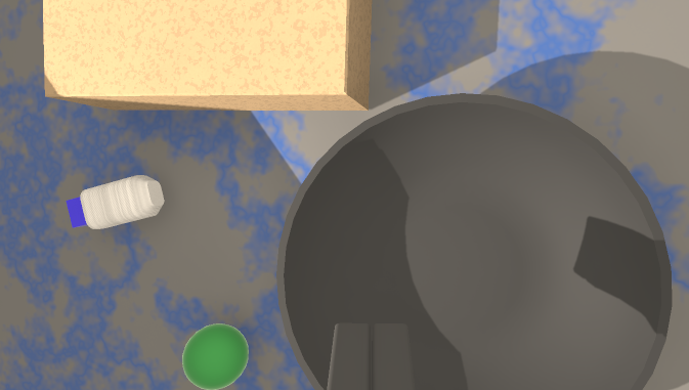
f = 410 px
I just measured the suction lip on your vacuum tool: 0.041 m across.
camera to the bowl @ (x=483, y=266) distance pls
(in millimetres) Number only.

168

